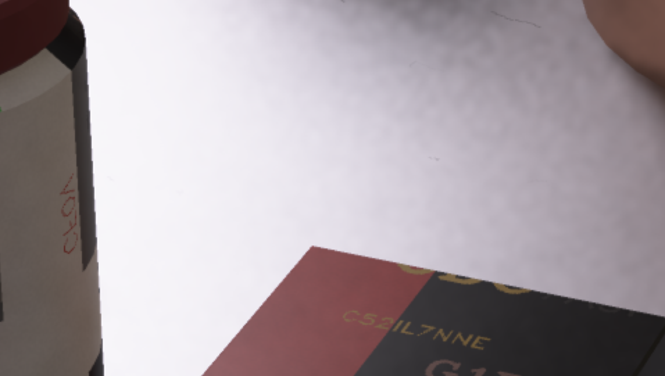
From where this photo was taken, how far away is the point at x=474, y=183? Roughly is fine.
roughly 87 cm
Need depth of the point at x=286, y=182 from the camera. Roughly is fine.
roughly 88 cm
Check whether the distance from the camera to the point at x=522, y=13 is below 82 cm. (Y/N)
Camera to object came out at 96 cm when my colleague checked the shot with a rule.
N
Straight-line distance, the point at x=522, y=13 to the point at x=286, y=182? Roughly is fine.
roughly 11 cm
